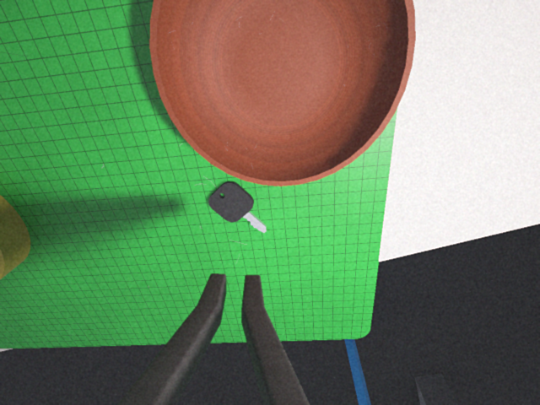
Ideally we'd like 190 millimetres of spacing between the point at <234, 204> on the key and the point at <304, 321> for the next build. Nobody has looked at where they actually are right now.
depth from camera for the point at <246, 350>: 1831 millimetres
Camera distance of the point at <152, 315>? 262 millimetres
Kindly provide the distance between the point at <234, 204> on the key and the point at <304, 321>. 144 millimetres
